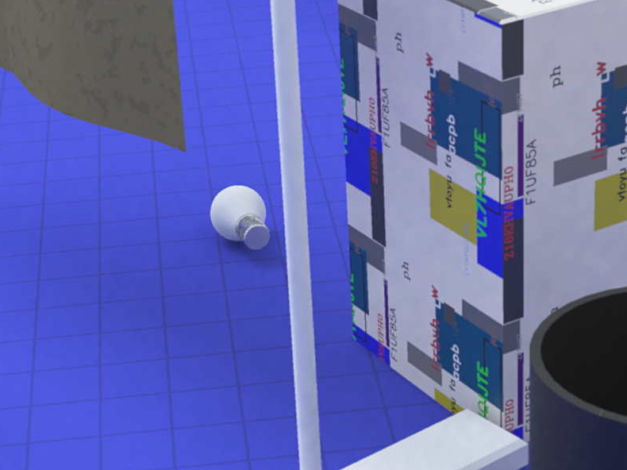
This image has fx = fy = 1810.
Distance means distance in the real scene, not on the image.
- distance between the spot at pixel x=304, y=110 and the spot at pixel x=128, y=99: 35 cm
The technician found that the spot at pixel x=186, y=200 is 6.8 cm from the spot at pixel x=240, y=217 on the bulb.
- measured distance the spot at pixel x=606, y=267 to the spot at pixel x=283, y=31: 17.8 cm
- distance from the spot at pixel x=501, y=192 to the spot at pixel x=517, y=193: 0.7 cm
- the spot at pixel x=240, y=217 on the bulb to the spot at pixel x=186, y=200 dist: 6.8 cm
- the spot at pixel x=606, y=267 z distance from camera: 64 cm
